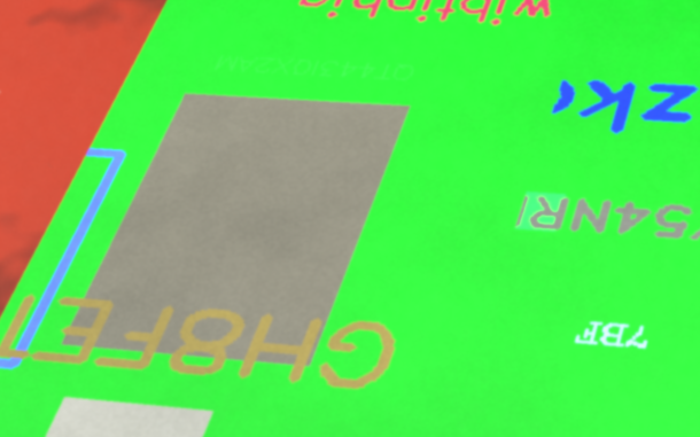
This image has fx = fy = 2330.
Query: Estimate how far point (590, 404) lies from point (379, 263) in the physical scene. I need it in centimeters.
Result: 4.7 cm
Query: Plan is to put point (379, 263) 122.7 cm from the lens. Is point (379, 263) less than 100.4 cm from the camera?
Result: yes
